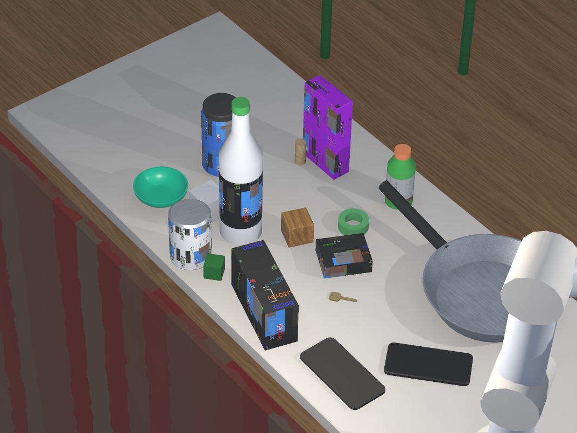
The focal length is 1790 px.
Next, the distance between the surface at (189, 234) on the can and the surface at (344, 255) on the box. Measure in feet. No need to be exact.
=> about 1ft
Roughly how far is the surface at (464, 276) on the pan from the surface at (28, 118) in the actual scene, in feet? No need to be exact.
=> about 3ft
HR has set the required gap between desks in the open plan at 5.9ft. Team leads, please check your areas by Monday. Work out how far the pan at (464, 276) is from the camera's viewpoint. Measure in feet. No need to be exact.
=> about 10ft
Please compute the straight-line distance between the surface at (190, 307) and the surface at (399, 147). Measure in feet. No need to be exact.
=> about 4ft
